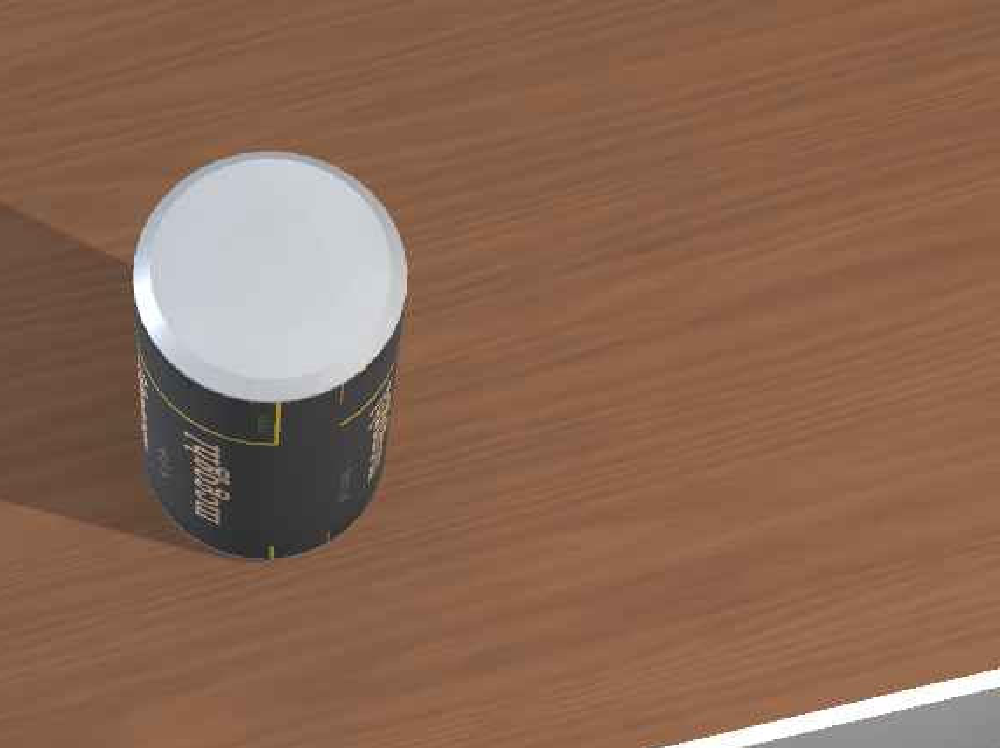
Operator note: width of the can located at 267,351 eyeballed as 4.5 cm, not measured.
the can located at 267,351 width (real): 6.3 cm
